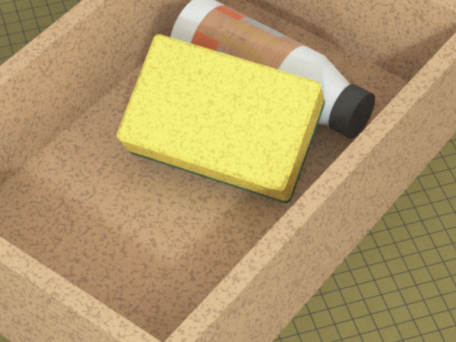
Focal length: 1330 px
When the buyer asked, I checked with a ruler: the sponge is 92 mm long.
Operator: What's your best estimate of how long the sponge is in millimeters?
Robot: 92 mm
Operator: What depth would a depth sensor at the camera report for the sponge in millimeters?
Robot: 653 mm
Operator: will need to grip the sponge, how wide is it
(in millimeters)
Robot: 61 mm
